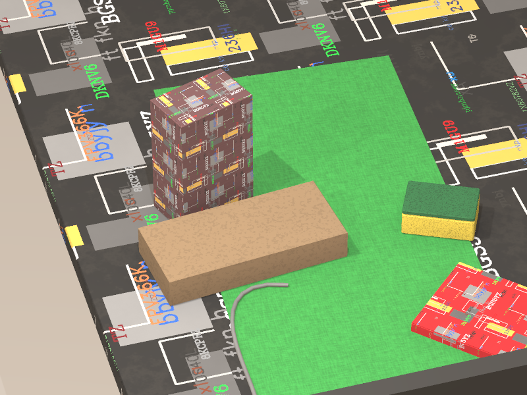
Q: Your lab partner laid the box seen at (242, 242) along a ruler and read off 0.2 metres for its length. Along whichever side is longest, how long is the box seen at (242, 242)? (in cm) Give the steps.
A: True span = 20.0 cm (given)
There's nothing to calculate: the length is 20.0 cm.
